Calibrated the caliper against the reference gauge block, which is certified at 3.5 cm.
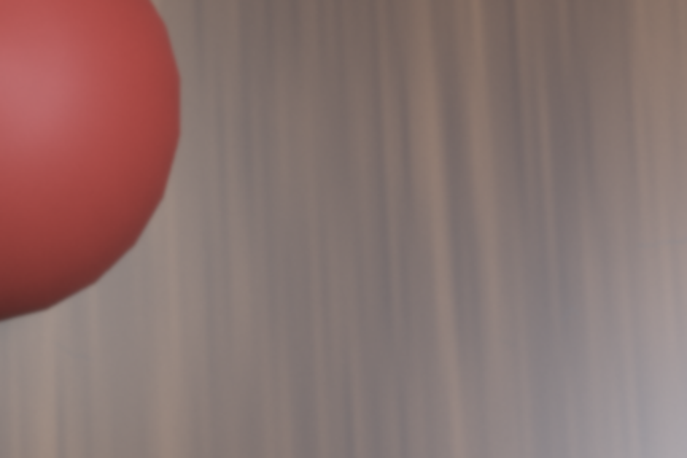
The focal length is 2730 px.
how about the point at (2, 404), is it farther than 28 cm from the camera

Yes.

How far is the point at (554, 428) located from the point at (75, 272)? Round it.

8 cm.

